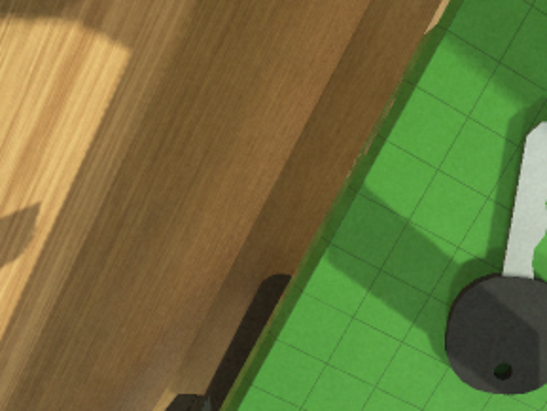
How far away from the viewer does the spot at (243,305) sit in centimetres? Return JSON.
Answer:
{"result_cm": 114.2}
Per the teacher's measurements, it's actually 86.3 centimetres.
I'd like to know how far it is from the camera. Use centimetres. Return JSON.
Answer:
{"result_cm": 86.3}
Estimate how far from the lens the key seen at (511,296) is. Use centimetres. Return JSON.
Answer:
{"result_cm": 9}
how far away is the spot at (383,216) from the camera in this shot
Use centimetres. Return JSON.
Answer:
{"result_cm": 9.3}
